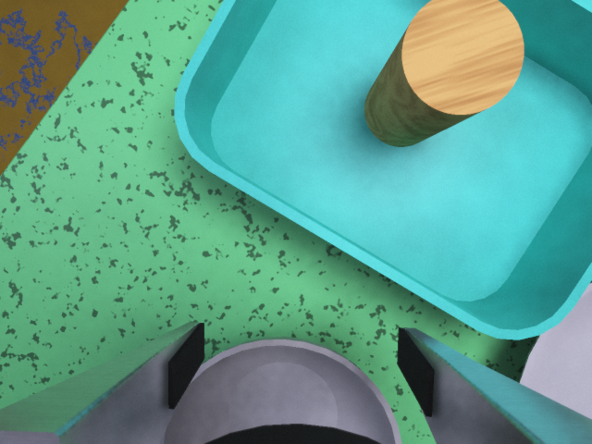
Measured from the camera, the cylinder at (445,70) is 12.2 cm away.
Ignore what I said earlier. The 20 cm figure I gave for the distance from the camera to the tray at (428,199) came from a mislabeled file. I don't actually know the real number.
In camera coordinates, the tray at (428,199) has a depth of 19.9 cm.
